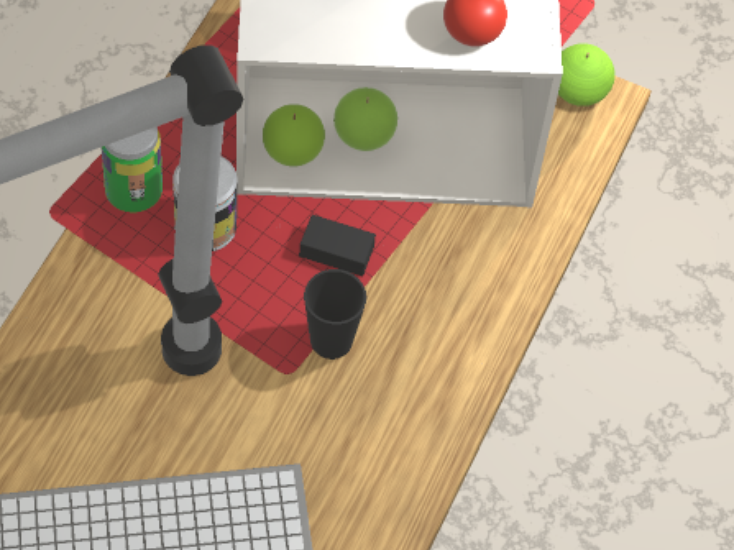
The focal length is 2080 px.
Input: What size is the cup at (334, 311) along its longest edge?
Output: About 0.1 m.
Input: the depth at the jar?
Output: About 2.42 m.
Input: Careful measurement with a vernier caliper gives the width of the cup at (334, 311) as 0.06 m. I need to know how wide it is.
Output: 0.06 m.
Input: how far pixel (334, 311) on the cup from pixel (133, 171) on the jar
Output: About 0.27 m.
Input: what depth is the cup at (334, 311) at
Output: About 2.31 m.
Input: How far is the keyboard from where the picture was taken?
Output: About 2.16 m.
